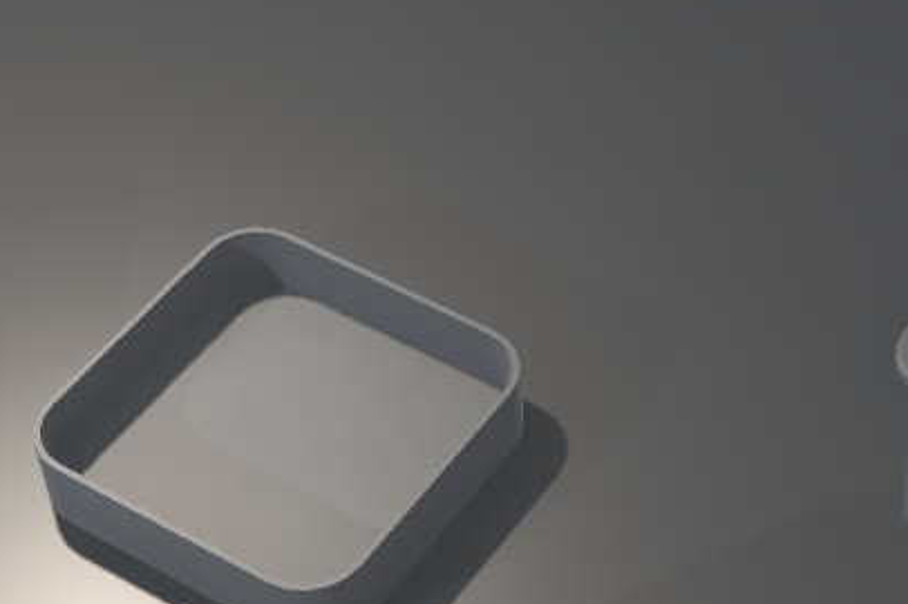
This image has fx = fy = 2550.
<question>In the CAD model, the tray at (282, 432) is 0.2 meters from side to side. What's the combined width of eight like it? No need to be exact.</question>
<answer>1.6 meters</answer>
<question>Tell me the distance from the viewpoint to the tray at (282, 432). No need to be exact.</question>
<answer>~1.3 meters</answer>
